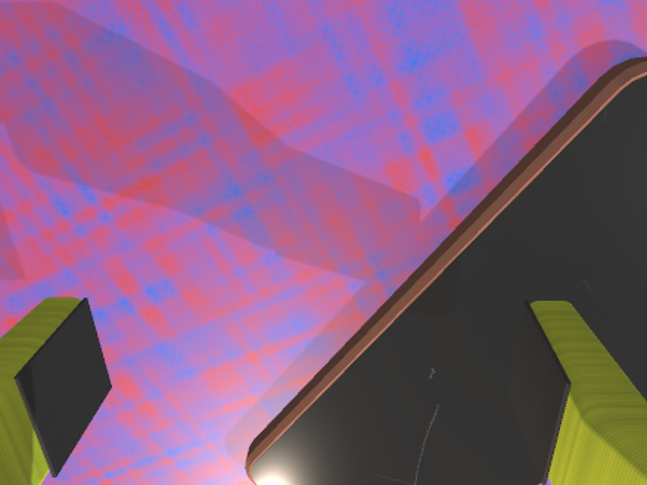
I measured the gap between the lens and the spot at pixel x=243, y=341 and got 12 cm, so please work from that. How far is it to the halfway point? Going by the figure you gave, it's 6 cm.
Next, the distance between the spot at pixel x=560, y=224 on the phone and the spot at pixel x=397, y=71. Straight line: 4.1 cm.
